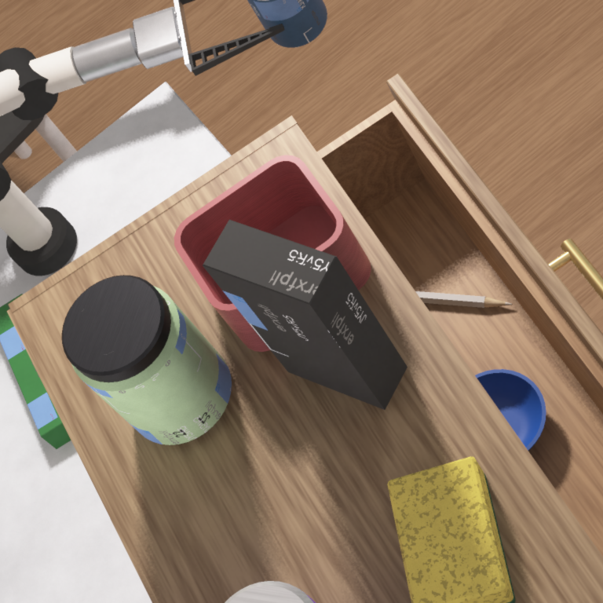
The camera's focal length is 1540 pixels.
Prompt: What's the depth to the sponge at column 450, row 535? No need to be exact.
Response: 0.99 meters

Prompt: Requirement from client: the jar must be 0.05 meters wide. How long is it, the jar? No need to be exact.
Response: 0.14 meters

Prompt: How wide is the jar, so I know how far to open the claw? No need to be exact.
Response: 0.08 meters

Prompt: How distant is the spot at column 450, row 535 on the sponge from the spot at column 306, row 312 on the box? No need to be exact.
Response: 0.17 meters

